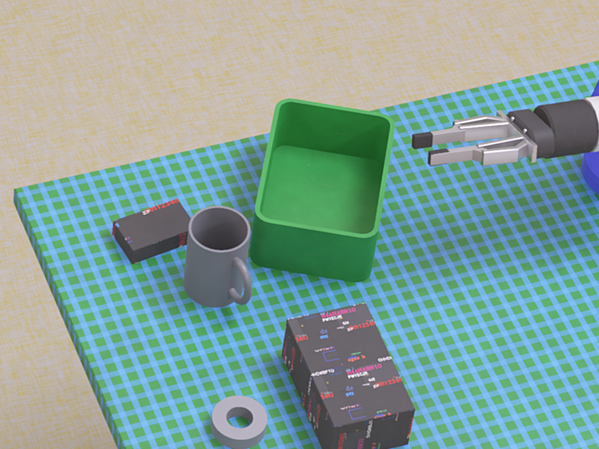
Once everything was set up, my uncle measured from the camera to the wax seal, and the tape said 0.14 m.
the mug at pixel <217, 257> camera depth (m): 3.36
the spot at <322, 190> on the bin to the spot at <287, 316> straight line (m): 0.21
